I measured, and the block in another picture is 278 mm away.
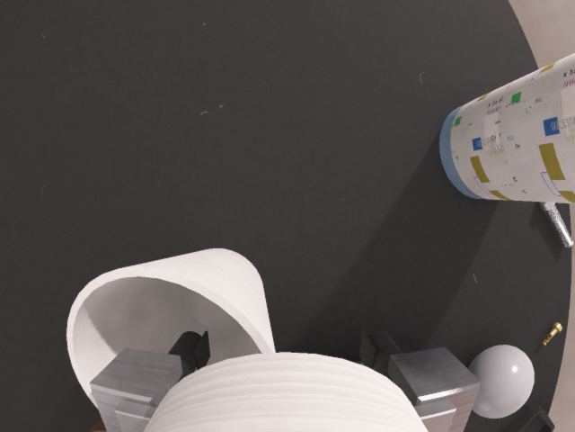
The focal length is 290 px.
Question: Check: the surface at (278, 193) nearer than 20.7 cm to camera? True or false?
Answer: true

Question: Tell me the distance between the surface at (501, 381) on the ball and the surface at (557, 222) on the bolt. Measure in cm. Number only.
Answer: 13.8

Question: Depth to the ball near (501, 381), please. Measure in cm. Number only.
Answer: 14.2

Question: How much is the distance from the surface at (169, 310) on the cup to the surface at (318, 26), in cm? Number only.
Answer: 20.9

